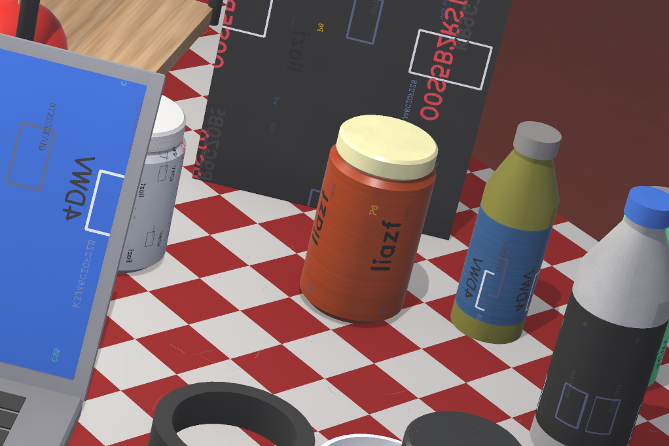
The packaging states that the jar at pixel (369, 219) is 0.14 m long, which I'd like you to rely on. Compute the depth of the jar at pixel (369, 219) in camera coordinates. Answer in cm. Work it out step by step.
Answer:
True size = 14.0 cm, as given
Opposite edges: (343, 321), (394, 118)
Size in the image = sqrt((394 - 343)**2 + (321 - 118)**2) = 209 px
Focal length ~ 2280 px
Distance = focal length * true size / size in the image = 2280 * 14.0 / 209 = 152.7 cm
